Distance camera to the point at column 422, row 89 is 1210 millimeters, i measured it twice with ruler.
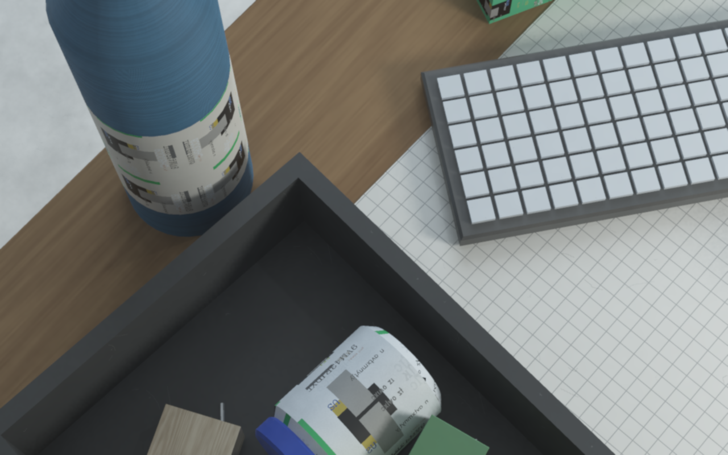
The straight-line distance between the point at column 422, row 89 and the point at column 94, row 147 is 1405 millimeters.
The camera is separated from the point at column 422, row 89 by 1210 millimeters.
